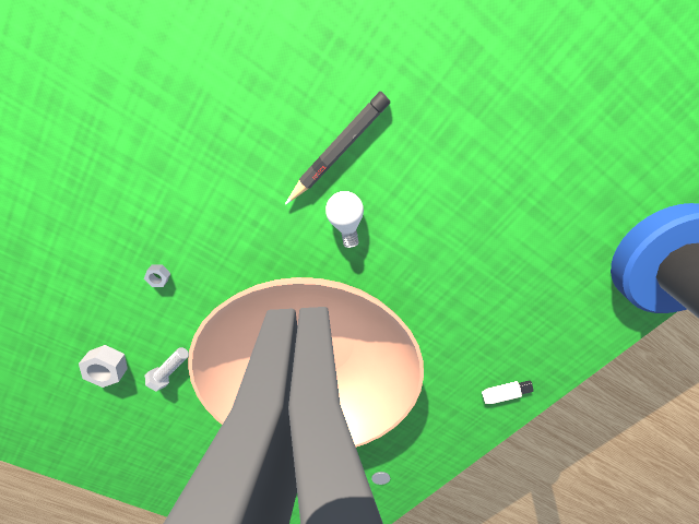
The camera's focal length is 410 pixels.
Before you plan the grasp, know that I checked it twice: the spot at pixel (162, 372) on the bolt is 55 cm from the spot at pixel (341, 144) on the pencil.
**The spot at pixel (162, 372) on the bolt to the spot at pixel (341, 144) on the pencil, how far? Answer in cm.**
55 cm.

